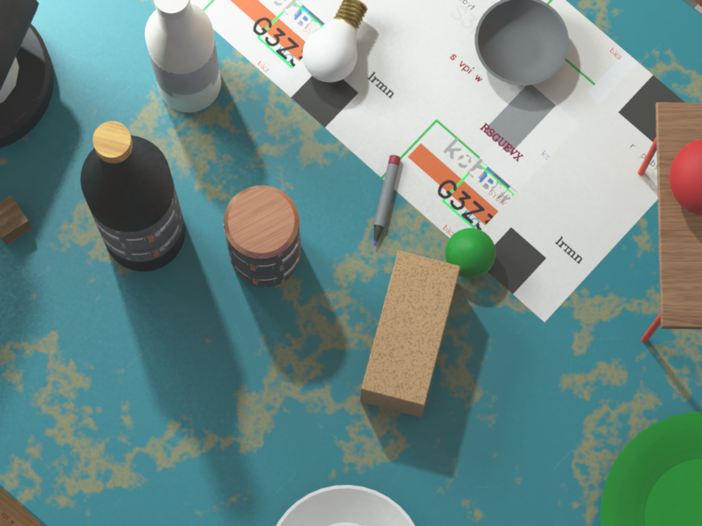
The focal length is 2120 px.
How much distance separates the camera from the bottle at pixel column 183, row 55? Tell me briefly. The z-distance from the camera to the bottle at pixel column 183, row 55 is 1.85 meters.
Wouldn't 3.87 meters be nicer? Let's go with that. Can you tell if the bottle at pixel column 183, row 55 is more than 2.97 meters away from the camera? no
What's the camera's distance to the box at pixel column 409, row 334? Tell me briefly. The distance between the lens and the box at pixel column 409, row 334 is 1.88 meters.
